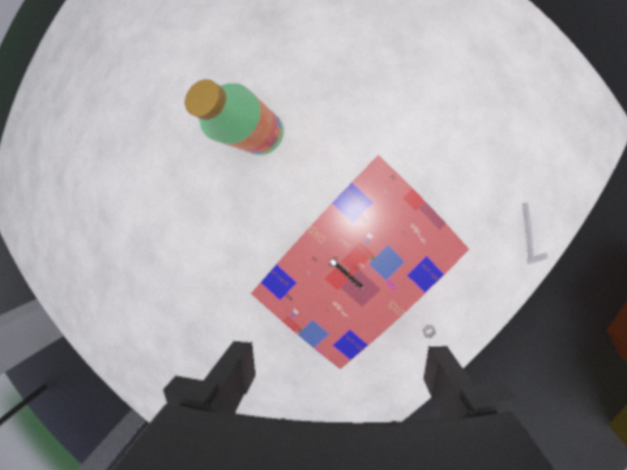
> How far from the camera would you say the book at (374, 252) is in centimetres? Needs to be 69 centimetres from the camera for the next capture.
30
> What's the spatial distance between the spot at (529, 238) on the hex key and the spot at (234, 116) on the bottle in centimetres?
35.5
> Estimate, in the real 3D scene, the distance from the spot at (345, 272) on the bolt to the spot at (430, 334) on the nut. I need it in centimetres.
14.7
